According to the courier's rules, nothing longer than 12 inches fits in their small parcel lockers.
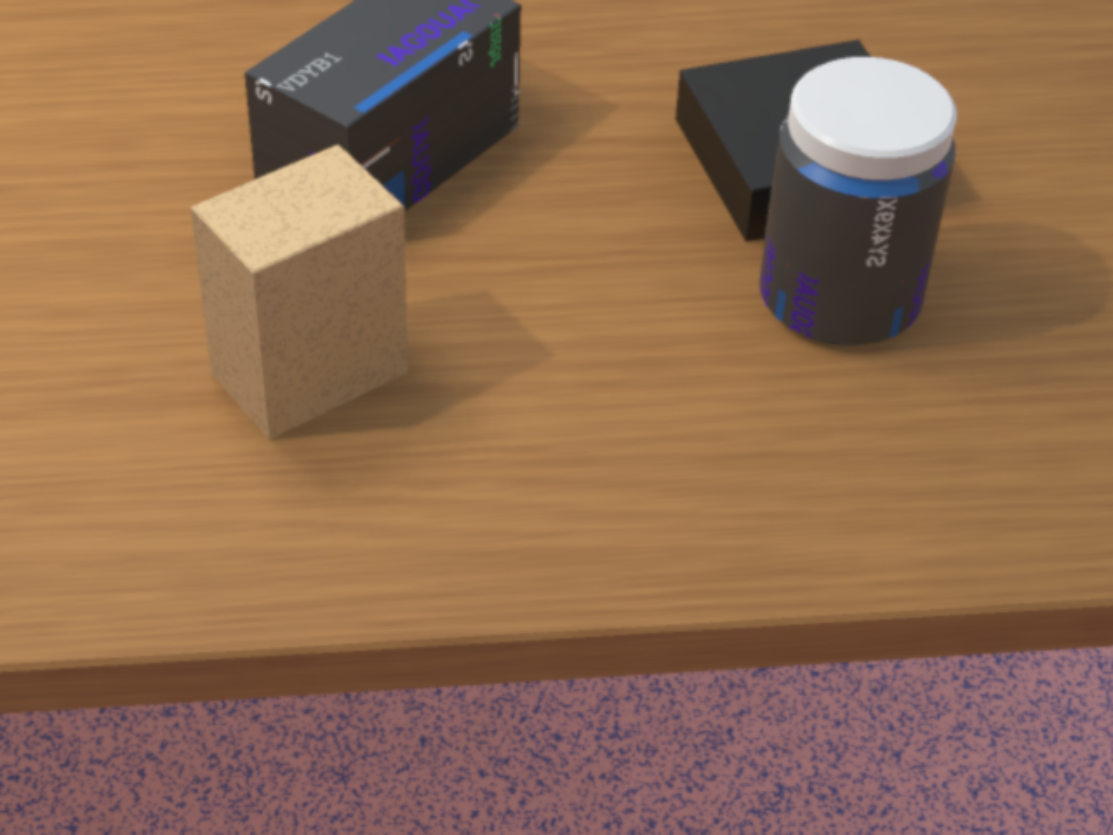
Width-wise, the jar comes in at 2.8 inches.
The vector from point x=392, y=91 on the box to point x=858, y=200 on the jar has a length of 8.3 inches.
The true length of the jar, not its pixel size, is 4.8 inches.
